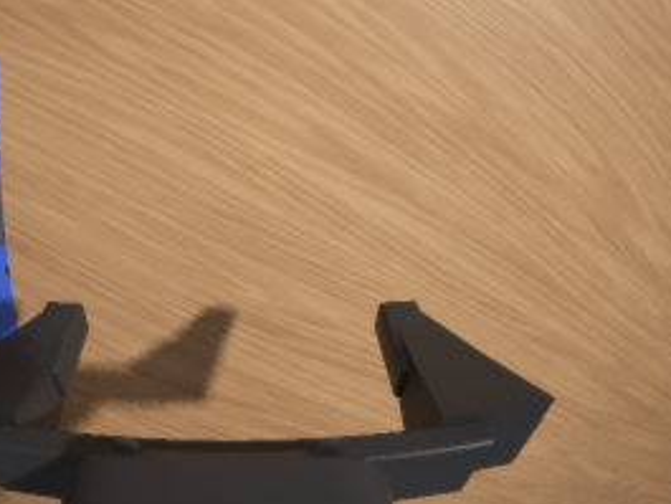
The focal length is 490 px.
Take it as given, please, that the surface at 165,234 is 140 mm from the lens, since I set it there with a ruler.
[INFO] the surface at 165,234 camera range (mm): 140
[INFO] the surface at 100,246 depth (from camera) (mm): 138
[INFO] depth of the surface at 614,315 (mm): 189
